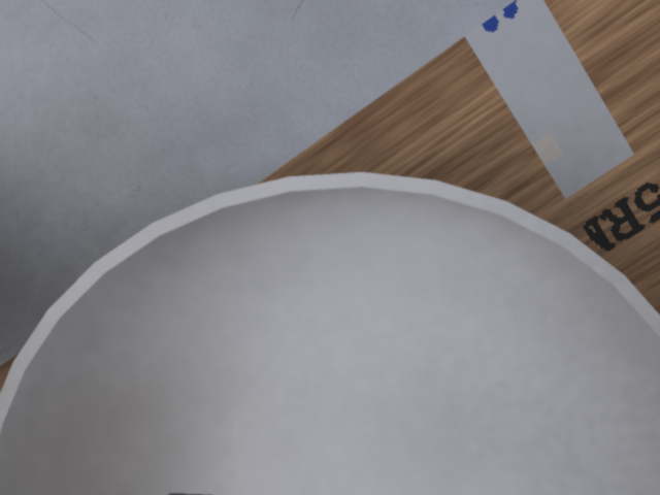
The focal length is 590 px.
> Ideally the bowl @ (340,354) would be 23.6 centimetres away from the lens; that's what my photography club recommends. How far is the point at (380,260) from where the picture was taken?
about 15.7 centimetres
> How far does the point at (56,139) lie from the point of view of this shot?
about 16.4 centimetres
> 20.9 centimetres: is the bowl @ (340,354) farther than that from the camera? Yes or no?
no
